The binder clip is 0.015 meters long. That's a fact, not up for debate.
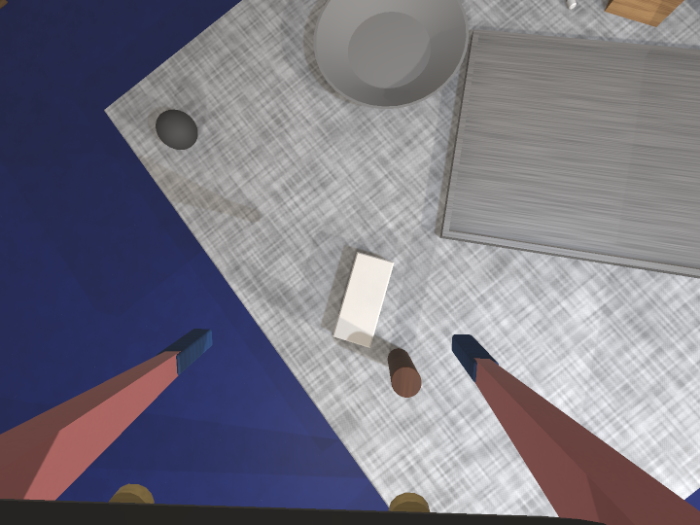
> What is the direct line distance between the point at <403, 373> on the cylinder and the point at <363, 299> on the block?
~0.092 meters
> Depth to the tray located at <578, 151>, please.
~0.343 meters
